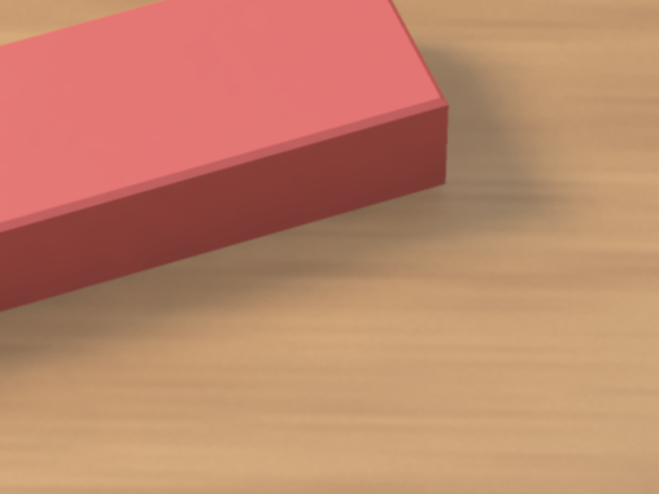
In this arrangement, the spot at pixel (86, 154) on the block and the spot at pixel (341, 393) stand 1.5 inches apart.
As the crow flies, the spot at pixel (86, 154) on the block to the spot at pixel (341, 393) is 1.5 inches.
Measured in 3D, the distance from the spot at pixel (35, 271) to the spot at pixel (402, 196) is 1.7 inches.
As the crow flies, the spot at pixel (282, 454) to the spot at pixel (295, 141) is 1.4 inches.
